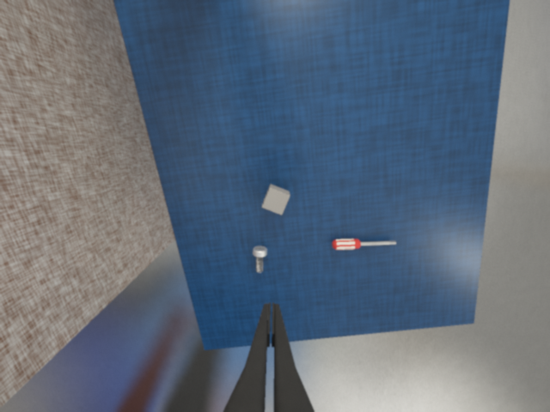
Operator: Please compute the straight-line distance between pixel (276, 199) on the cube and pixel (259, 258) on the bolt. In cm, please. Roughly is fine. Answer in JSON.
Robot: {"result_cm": 11}
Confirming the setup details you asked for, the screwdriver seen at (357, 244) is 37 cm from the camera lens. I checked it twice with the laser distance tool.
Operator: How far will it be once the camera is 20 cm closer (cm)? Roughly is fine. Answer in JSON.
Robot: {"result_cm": 17}
